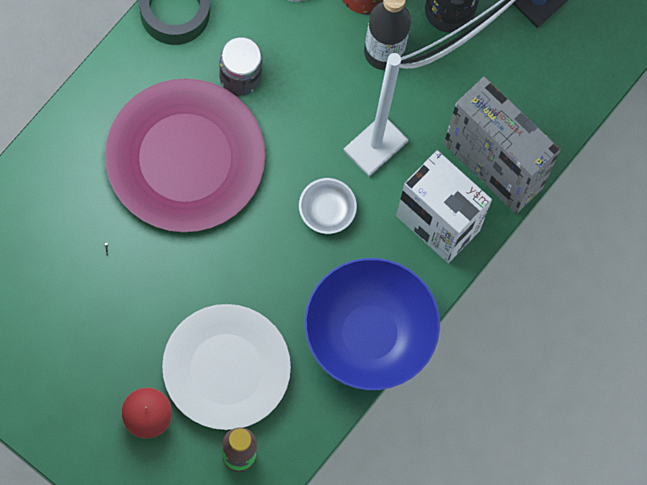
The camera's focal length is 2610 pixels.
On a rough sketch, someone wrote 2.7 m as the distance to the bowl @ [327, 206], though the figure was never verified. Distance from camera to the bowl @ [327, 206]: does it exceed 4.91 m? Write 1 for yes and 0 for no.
0

